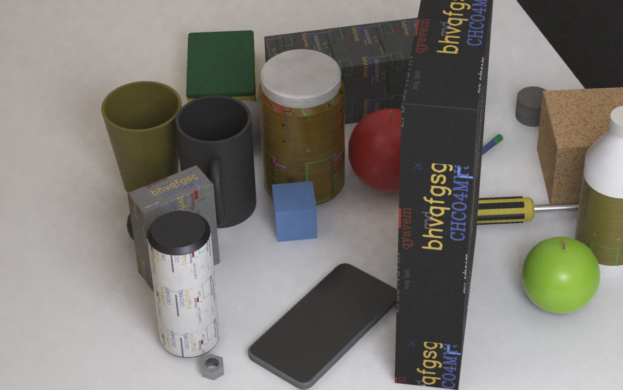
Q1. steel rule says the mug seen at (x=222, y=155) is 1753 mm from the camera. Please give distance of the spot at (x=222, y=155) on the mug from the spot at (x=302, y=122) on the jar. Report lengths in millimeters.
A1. 102 mm

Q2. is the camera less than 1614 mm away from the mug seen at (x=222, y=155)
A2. No

